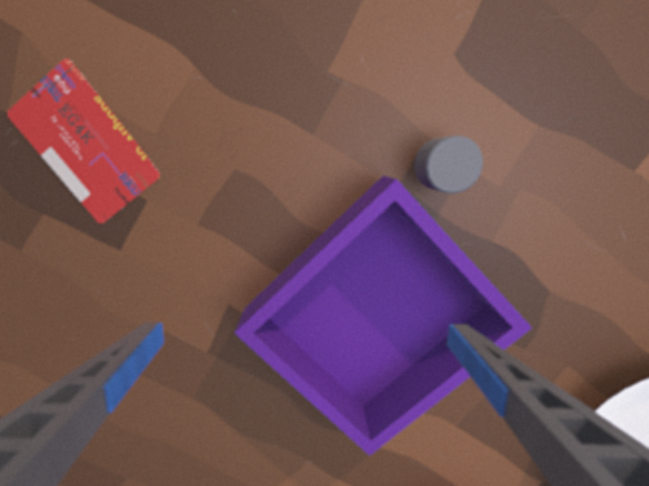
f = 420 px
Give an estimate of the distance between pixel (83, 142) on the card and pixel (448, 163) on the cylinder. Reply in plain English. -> Around 0.221m, point to point.
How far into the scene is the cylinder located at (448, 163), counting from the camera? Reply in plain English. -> Roughly 0.246m.
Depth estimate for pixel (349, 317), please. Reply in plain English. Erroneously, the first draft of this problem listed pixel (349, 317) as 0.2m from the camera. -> Approximately 0.291m.
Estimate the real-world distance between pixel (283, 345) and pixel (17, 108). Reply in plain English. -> 0.222m
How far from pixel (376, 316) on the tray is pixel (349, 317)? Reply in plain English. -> ~0.018m
